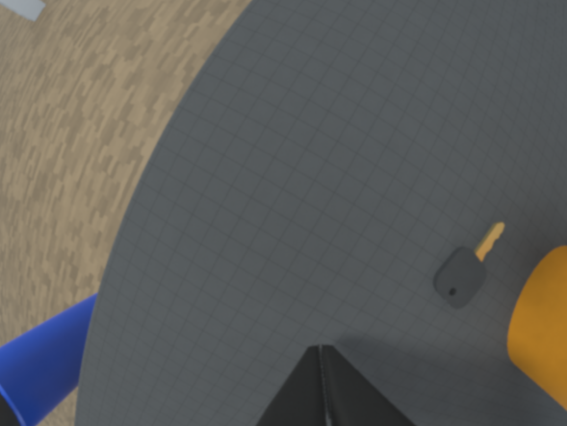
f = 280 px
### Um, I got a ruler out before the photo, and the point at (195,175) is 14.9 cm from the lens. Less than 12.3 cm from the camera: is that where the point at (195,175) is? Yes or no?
no

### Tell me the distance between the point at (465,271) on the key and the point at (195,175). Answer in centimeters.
~17.1 cm

